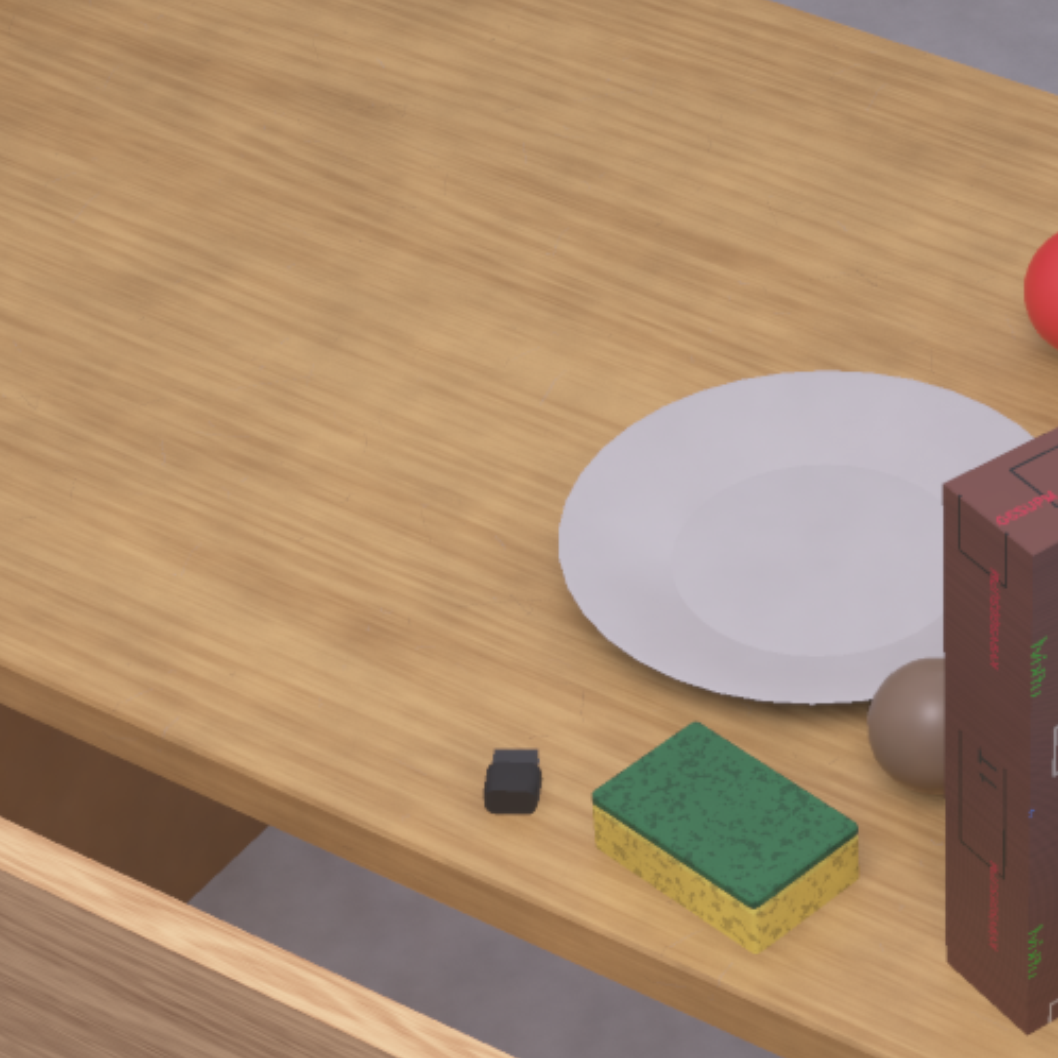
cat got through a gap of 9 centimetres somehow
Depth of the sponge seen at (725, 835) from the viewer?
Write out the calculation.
Actual span ~ 10.6 cm
Opposite edges: (628, 769), (825, 902)
Apparent span = sqrt((825 - 628)**2 + (902 - 769)**2) = 238 px
Focal length ~ 4140 px
Depth = focal length * actual span / apparent span = 4140 * 10.6 / 238 = 184.4 cm
